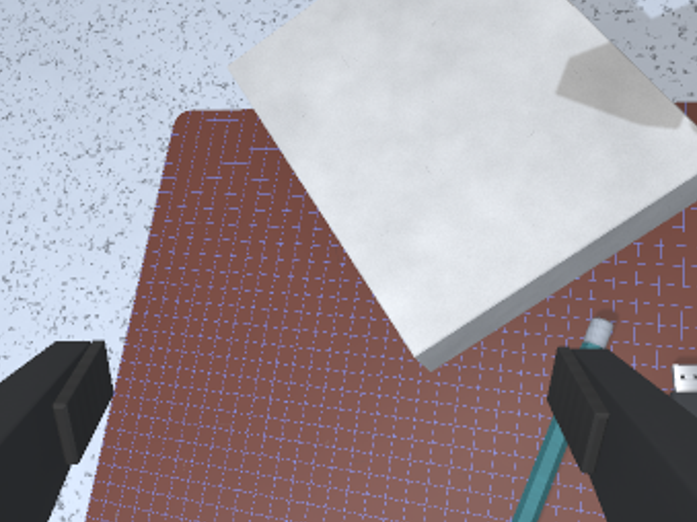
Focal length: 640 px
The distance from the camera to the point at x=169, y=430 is 14 inches.
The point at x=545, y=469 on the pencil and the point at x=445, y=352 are 2.7 inches apart.
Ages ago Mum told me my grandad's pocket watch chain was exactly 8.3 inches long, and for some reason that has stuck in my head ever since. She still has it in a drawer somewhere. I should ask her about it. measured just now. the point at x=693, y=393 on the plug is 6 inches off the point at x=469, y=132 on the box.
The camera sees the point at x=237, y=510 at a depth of 13.1 inches.
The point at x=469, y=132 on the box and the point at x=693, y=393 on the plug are 6 inches apart.
